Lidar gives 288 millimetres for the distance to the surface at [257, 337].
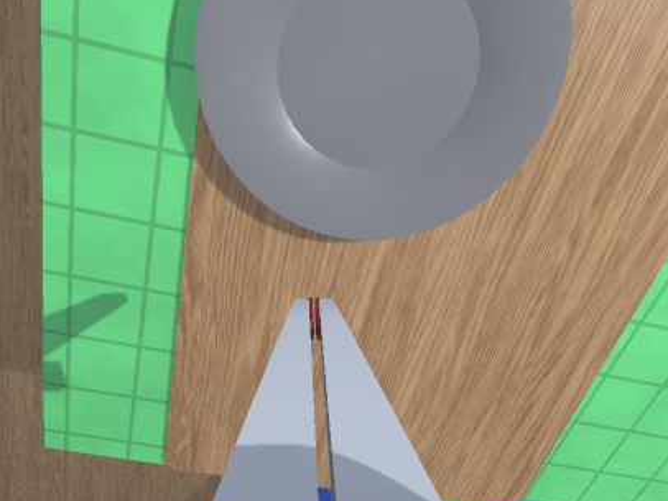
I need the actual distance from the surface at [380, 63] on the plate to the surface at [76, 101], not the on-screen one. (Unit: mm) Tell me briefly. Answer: Straight line: 157 millimetres.
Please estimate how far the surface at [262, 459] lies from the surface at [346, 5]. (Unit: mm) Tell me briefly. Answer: 191 millimetres
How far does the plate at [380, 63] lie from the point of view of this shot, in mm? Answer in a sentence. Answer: The depth is 214 millimetres.
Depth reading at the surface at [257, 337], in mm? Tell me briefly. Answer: 288 millimetres from the camera.
